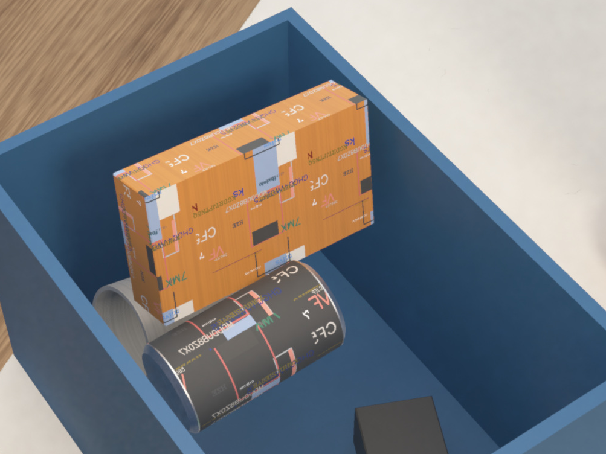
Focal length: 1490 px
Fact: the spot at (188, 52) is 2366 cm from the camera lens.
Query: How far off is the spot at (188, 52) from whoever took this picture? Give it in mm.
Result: I think there's been a mix-up: it looks like 2366 millimetres, not 2366 cm.
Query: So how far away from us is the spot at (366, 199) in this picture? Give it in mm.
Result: Around 1023 millimetres.
